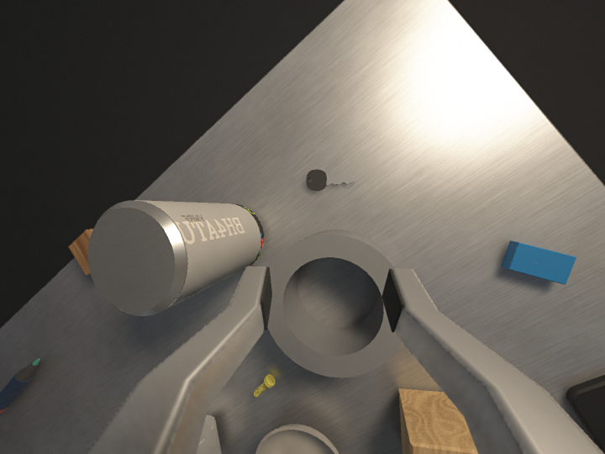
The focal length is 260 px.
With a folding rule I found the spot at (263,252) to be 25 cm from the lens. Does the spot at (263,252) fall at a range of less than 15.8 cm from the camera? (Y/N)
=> N
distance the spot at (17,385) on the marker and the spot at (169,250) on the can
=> Around 38.5 cm
